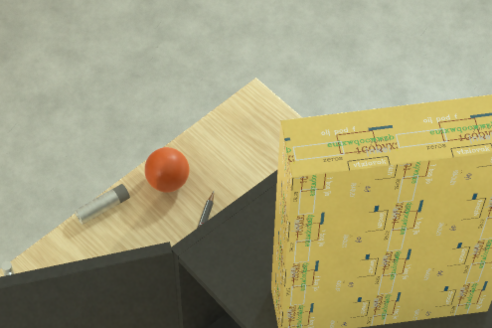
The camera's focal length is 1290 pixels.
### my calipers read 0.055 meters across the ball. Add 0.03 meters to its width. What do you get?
That would be 0.085 meters.

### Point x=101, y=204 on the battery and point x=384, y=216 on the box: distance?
The direct distance between point x=101, y=204 on the battery and point x=384, y=216 on the box works out to 0.587 meters.

